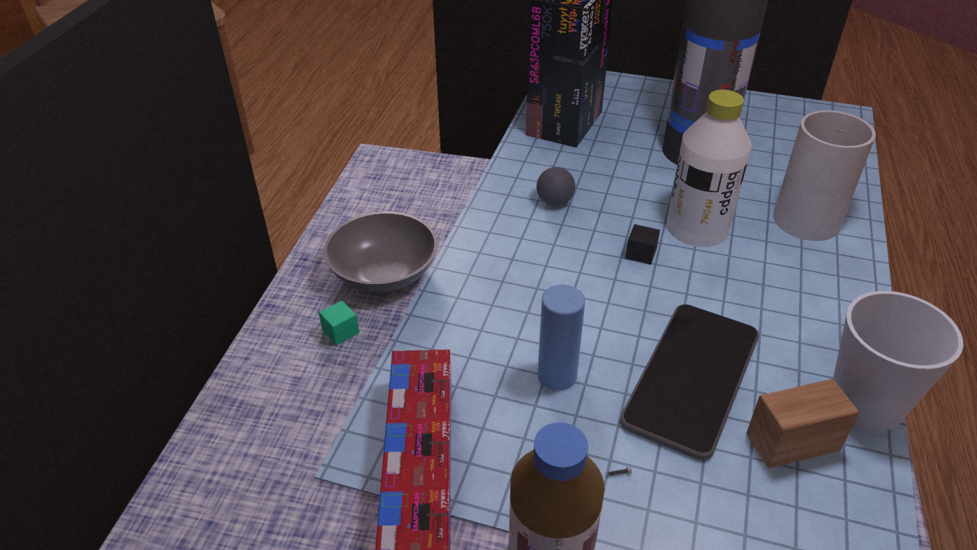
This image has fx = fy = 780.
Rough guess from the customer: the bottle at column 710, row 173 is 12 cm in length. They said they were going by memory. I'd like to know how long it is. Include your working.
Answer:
Depth ≈ 72.0 cm
Edges: (691, 244), (729, 90)
Size in the image = √((729 - 691)² + (244 - 90)²) = 159 px
Actual size = depth × size in the image / focal length = 72.0 × 159 / 780 = 14.7 cm
